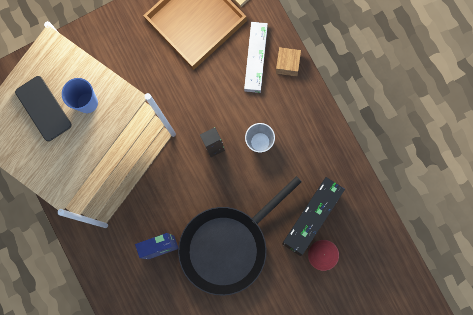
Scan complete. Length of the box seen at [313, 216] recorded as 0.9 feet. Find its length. 0.9 feet.
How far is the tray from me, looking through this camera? 10.6 feet.
